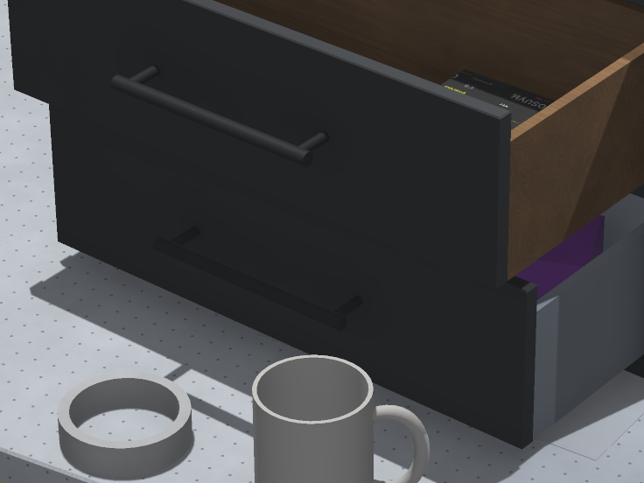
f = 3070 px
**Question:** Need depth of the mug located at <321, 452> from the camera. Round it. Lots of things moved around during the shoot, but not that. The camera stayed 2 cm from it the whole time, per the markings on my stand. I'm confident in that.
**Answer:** About 2 metres, going by the photo. Is 2 cm a typo?

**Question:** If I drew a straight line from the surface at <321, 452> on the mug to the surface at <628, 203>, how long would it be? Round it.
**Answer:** around 0.4 metres

